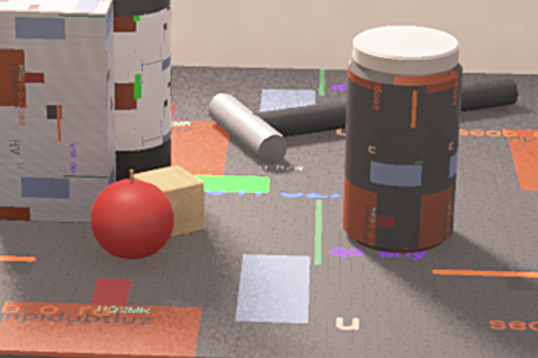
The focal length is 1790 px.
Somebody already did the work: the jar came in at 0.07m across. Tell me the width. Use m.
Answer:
0.07
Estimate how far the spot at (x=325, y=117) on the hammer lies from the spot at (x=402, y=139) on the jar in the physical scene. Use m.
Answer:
0.23
